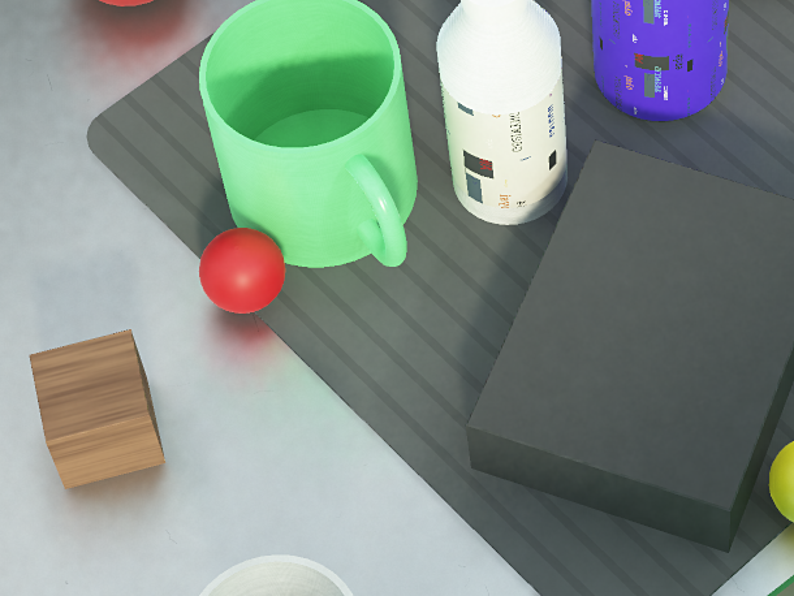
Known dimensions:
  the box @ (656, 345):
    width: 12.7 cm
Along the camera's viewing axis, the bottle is 118.8 cm out.
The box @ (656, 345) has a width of 12.7 cm.
